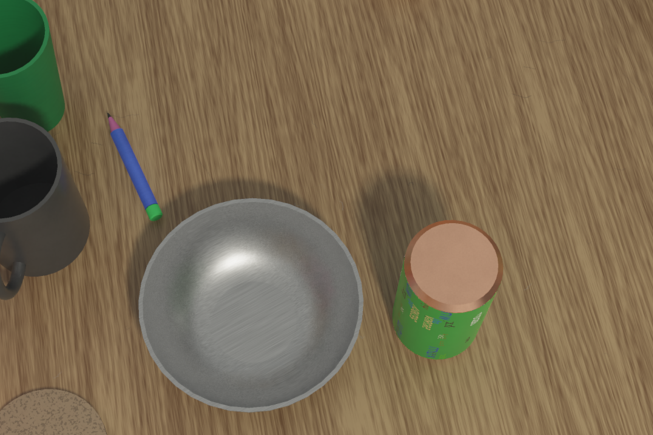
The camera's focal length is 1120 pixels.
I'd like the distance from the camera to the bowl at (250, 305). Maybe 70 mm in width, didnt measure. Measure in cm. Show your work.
Physical size: about 16.1 cm
Edges: (173, 382), (328, 227)
Size in the image = sqrt((328 - 173)^2 + (382 - 227)^2) = 219 px
Distance from the camera = focal length * physical size / size in the image = 1120 * 16.1 / 219 = 82.3 cm
